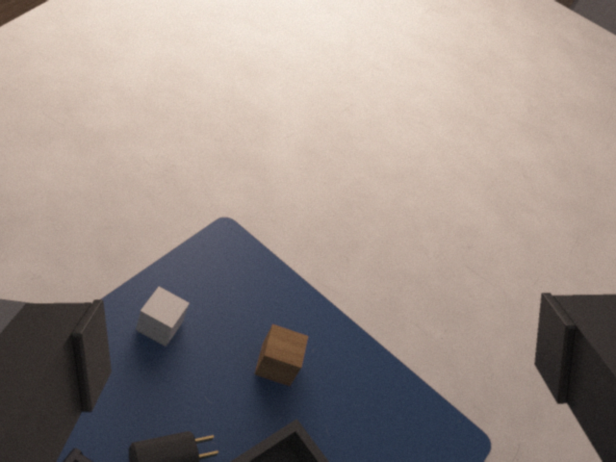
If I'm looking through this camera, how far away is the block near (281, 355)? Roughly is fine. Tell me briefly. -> Maybe 24 inches.
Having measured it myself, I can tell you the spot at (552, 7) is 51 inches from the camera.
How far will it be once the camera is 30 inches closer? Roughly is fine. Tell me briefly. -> Going by the figure you gave, it's 21 inches.
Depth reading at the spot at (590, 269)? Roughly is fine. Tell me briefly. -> 34 inches from the camera.
